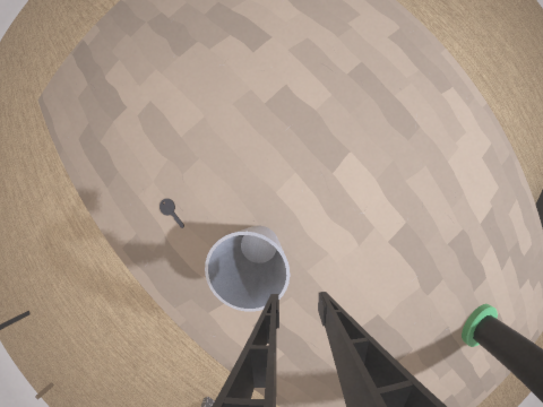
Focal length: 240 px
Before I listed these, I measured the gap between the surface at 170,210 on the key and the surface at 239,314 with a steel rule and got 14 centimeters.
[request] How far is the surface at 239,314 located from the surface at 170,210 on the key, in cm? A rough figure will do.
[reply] 14 centimeters
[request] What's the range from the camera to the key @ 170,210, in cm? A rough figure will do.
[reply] 25 centimeters
